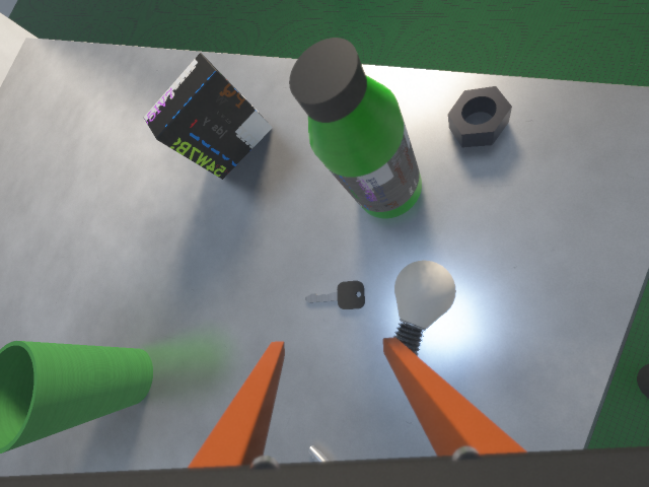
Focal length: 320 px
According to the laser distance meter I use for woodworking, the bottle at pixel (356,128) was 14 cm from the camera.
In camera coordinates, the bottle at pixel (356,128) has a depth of 14 cm.
